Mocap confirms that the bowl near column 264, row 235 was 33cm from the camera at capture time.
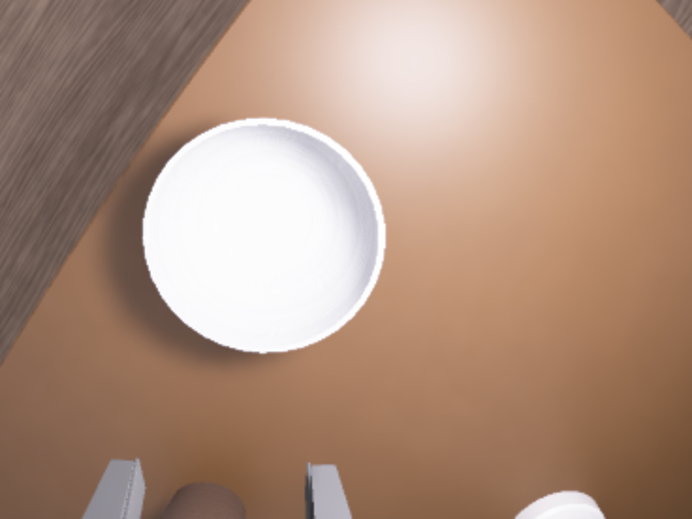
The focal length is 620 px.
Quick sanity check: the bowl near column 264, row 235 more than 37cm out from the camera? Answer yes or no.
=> No.
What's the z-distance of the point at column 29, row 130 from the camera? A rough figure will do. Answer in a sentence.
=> The depth at the point at column 29, row 130 is 96cm.
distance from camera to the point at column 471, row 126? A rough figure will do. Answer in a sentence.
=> Seen from the camera, the point at column 471, row 126 lies at a depth of 32cm.
